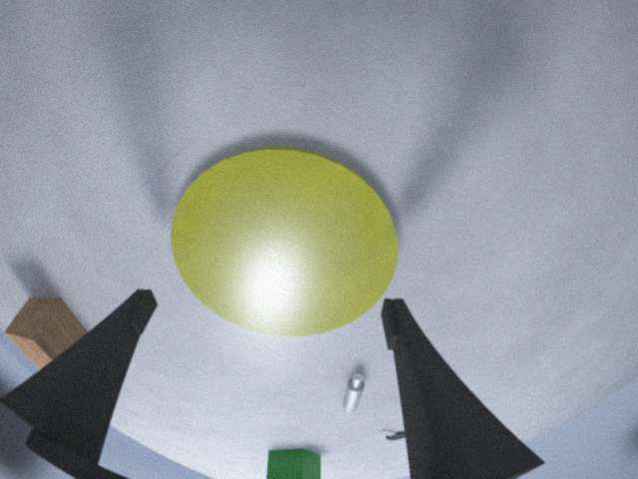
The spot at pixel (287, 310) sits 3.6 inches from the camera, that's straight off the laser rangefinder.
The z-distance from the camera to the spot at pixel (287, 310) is 3.6 inches.
